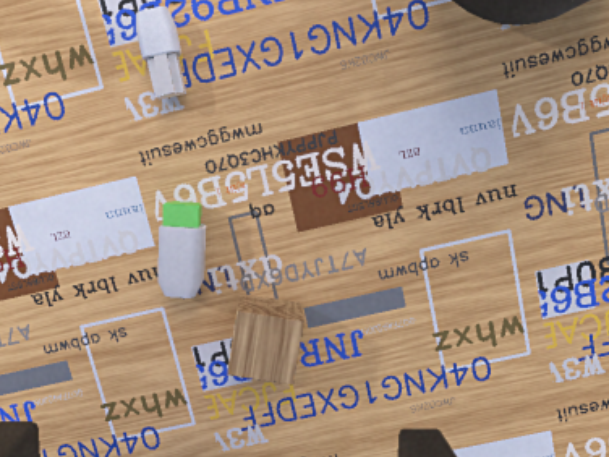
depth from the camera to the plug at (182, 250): 19.9 centimetres
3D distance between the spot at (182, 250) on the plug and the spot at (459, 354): 12.9 centimetres
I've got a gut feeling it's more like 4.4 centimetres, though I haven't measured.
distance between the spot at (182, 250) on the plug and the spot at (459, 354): 12.9 centimetres
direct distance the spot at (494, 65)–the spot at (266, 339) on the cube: 14.3 centimetres
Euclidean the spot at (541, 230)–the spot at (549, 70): 6.5 centimetres
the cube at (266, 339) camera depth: 19.7 centimetres
